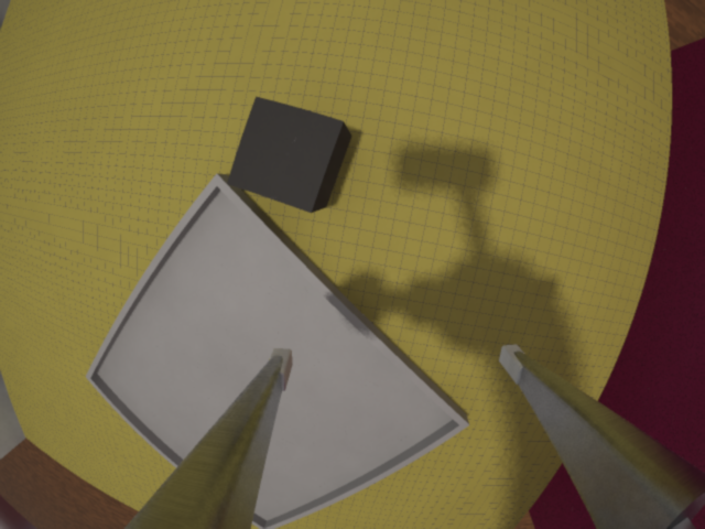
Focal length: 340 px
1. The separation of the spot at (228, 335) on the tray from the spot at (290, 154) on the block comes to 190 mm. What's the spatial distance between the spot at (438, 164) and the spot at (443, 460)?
around 311 mm
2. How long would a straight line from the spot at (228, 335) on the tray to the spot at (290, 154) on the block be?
190 mm
